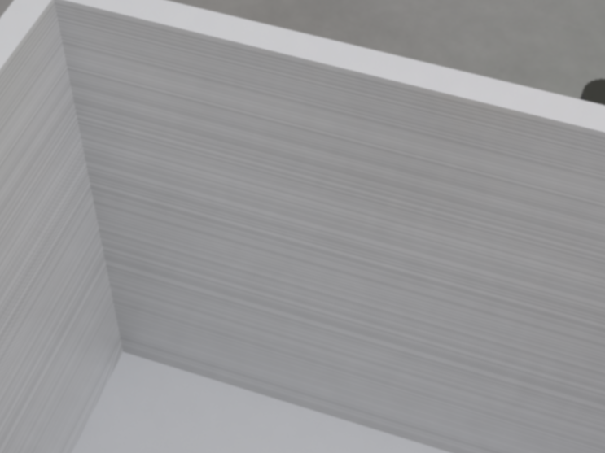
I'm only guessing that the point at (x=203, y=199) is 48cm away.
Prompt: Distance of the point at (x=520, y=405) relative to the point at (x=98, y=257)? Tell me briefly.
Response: A straight line from the point at (x=98, y=257) to the point at (x=520, y=405) would be 18.7cm long.

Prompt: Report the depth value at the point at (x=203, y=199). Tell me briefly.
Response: The camera sees the point at (x=203, y=199) at a depth of 38cm.

